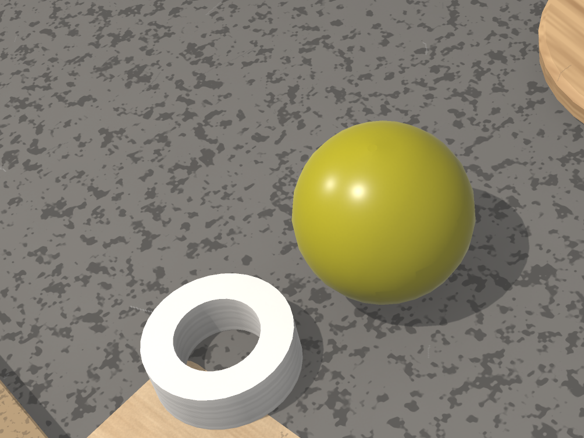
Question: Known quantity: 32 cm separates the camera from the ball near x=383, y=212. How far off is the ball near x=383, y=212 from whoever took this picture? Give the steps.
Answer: Depth = 32.0 cm (as stated)
No estimate is needed, so the answer is 32.0 cm.
